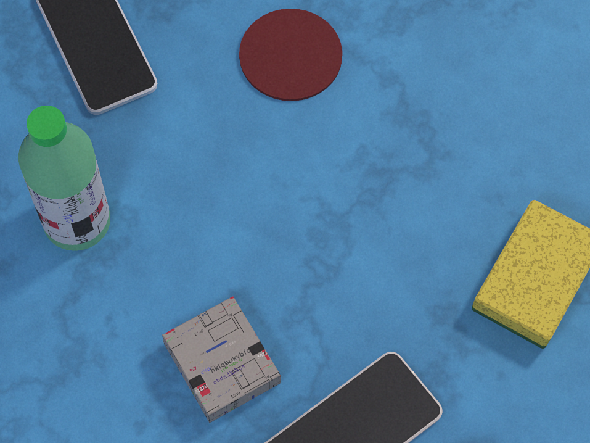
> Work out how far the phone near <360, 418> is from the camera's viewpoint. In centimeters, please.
around 120.6 centimetres
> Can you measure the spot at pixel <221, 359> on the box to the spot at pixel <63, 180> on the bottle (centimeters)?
around 20.7 centimetres
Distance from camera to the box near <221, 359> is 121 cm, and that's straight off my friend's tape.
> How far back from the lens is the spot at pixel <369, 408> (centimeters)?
around 121.6 centimetres
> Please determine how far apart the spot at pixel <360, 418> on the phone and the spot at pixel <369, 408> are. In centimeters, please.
around 1.2 centimetres
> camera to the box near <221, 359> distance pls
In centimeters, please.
121 centimetres
